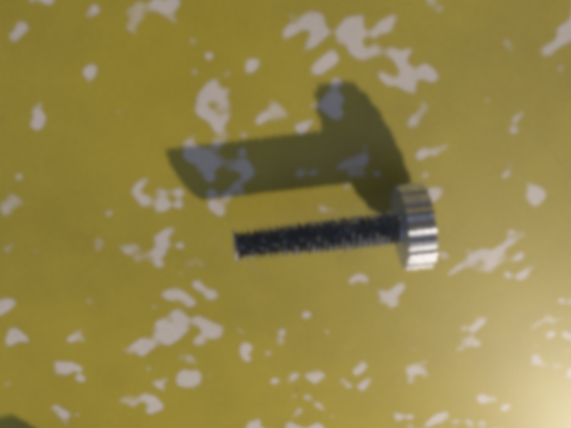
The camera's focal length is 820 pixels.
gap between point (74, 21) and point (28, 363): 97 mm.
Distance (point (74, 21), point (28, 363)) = 97 mm
